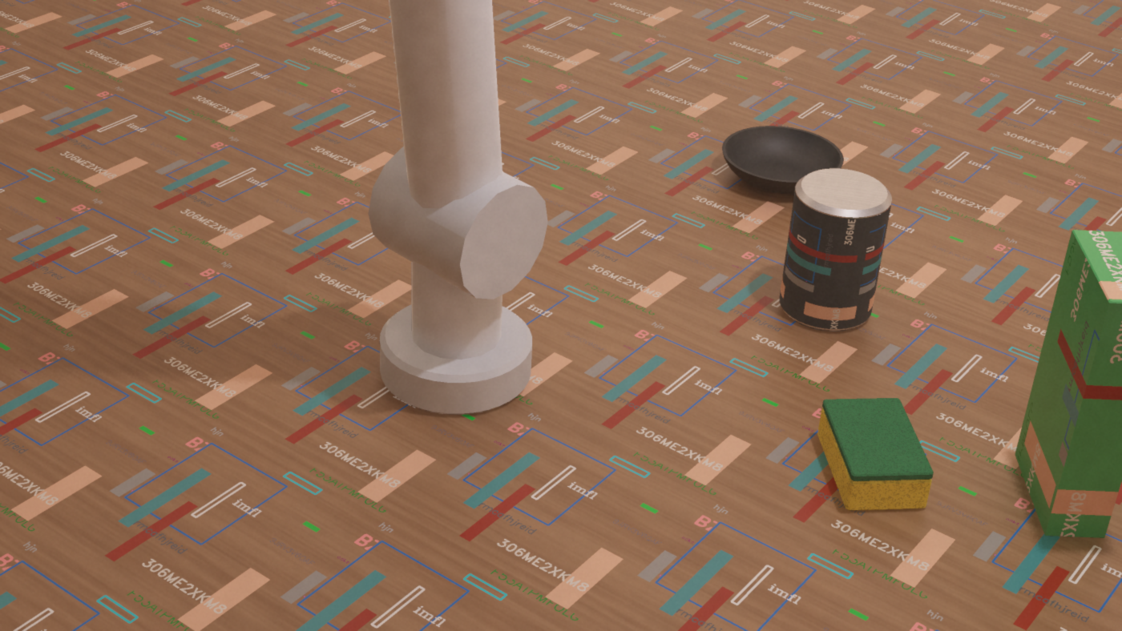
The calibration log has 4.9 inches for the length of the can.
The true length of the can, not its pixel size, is 4.9 inches.
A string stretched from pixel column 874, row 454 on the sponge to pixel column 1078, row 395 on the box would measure 5.5 inches.
